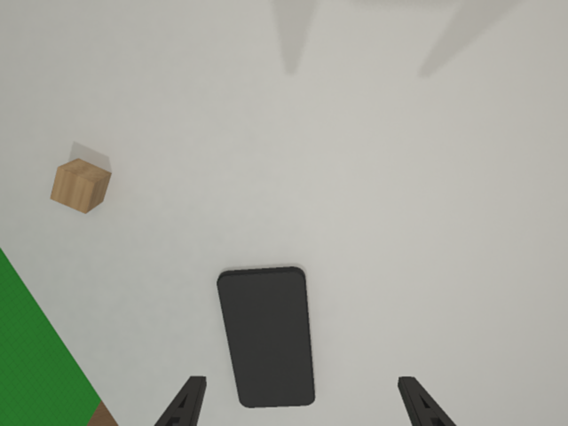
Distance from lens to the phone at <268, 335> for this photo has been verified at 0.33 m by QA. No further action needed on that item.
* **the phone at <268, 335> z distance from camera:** 0.33 m
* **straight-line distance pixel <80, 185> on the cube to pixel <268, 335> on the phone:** 0.201 m
